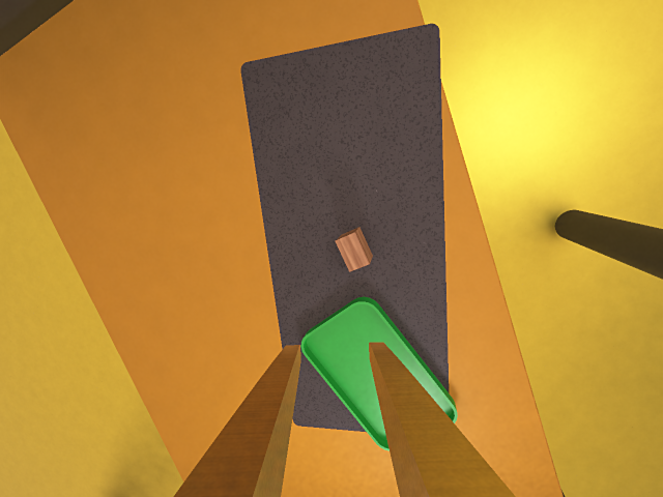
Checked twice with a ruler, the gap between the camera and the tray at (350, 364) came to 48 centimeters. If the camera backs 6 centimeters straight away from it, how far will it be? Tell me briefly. That would be 54 centimeters.
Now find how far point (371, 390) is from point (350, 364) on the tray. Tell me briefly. 5 centimeters
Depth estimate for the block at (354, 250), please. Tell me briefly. Depth: 40 centimeters.
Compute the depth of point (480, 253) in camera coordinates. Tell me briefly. That's 40 centimeters.
